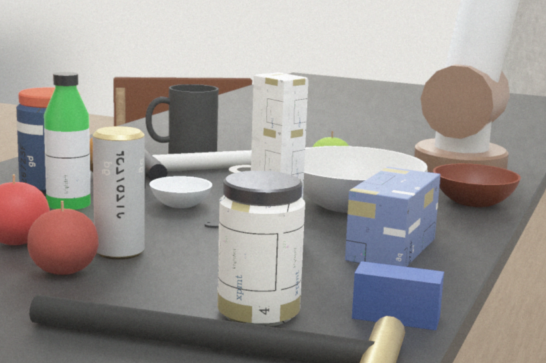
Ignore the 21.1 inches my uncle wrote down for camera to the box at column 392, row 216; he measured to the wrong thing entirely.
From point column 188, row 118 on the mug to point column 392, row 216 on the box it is 20.7 inches.
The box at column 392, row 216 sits 37.8 inches from the camera.
